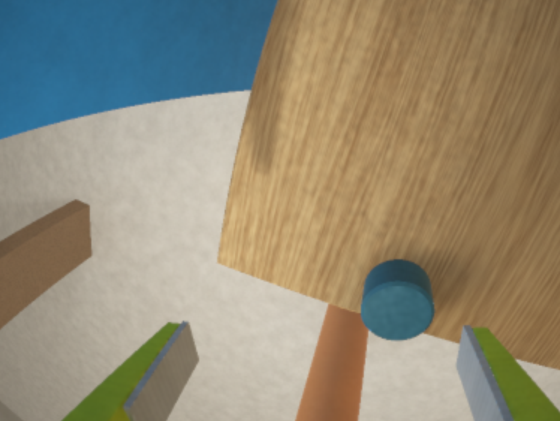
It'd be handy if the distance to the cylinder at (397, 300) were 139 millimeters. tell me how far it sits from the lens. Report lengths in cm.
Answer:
14 cm
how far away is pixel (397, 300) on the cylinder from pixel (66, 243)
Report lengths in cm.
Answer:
155.4 cm
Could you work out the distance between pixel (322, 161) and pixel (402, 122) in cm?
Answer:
3.8 cm
